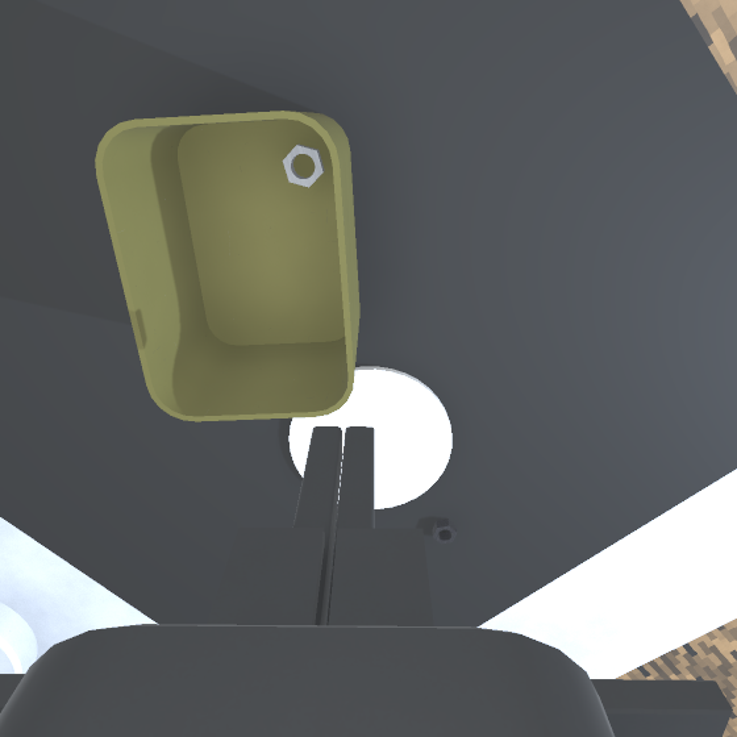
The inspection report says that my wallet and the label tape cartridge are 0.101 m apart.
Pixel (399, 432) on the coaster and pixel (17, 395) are 0.214 m apart.
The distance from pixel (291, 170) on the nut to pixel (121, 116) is 0.081 m.
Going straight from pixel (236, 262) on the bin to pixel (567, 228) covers 0.162 m.
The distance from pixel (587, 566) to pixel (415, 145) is 0.278 m.
